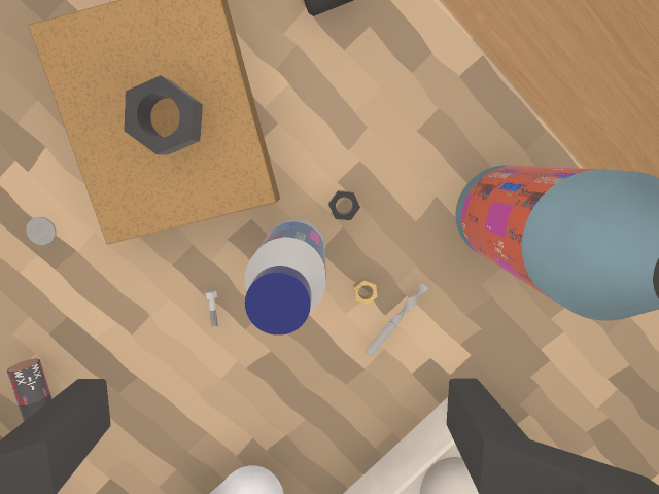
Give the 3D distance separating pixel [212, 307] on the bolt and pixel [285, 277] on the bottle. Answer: 5.7 inches.
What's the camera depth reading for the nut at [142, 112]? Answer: 10.2 inches.
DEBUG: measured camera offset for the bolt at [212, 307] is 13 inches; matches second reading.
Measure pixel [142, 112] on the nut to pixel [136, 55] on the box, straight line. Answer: 1.5 inches.
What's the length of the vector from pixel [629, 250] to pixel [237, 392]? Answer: 11.3 inches.
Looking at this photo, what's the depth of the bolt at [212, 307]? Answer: 13 inches.
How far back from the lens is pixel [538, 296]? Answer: 13.3 inches.
